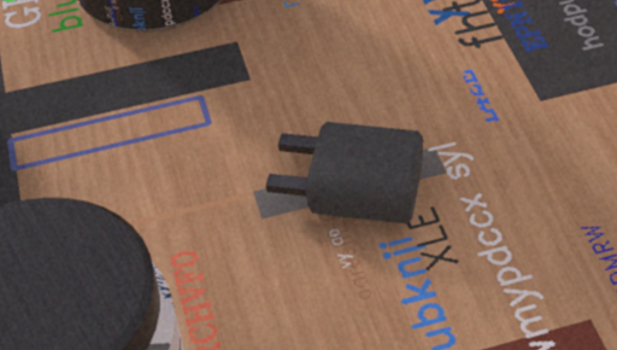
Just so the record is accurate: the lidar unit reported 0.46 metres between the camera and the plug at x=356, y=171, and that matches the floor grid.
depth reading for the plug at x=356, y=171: 0.46 metres.
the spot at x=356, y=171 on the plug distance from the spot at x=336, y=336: 0.063 metres.
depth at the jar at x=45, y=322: 0.316 metres.
